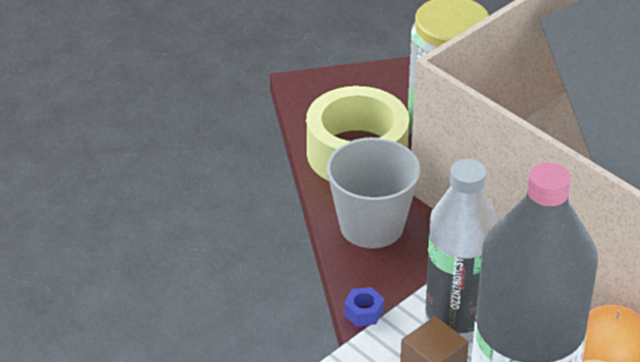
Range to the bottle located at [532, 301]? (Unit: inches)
44.5

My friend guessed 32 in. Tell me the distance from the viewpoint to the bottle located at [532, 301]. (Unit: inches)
44.5

